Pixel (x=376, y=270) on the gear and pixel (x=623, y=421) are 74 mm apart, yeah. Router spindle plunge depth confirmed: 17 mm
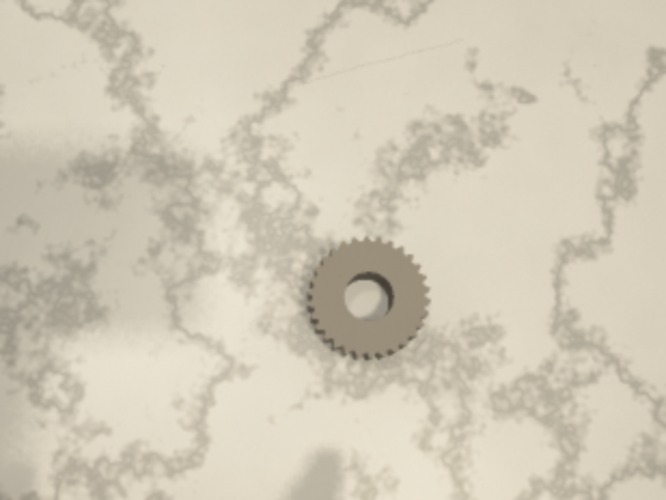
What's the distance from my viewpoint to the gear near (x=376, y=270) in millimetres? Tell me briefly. The camera is 203 mm from the gear near (x=376, y=270).
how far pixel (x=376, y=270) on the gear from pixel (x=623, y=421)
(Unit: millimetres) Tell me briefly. That's given as 74 mm.
